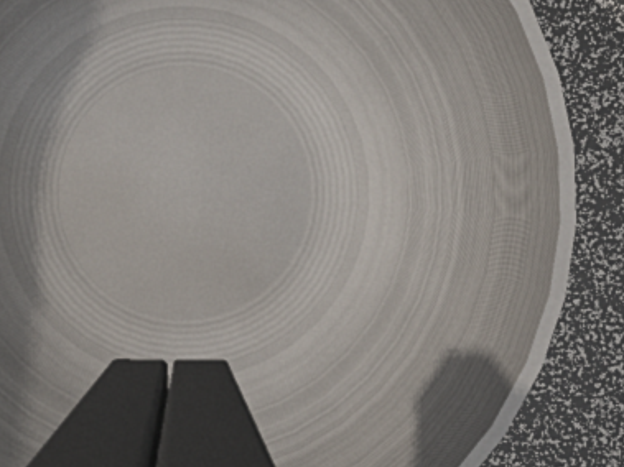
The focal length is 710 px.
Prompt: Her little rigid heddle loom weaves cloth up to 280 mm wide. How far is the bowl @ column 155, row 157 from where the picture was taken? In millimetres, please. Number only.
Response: 186

